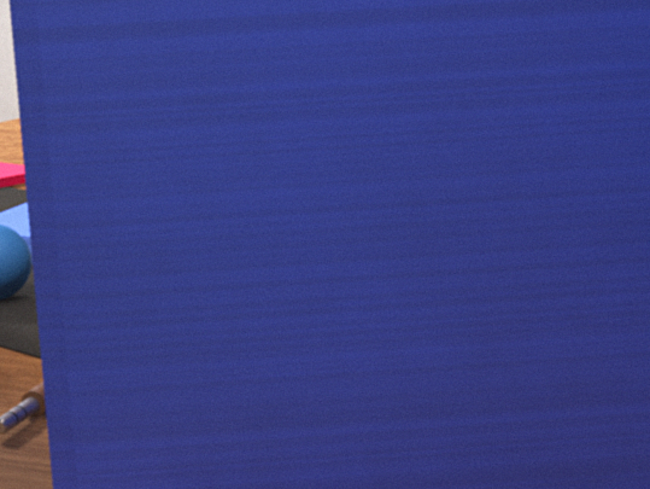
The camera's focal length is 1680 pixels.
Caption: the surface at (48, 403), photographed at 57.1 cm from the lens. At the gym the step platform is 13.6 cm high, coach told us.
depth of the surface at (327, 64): 55.2 cm.
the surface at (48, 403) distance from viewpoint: 57.1 cm.
